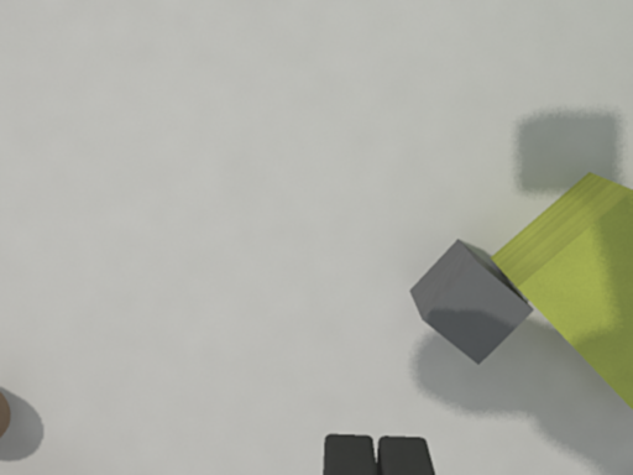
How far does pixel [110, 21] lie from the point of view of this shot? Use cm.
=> Roughly 22.8 cm.
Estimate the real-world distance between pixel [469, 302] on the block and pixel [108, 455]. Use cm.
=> The distance is about 18 cm.
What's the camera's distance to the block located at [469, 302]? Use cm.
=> Roughly 22.9 cm from the viewpoint.
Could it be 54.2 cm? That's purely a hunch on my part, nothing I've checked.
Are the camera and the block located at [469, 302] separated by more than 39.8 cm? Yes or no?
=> no
